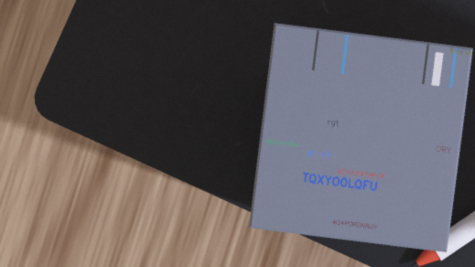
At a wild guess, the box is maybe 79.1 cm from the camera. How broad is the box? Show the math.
Distance from the camera ~ 44.4 cm
Opposite edges: (262, 125), (458, 150)
Size in the image = sqrt((458 - 262)**2 + (150 - 125)**2) = 198 px
Focal length ~ 1270 px
Real size = distance from the camera * size in the image / focal length = 44.4 * 198 / 1270 = 6.9 cm
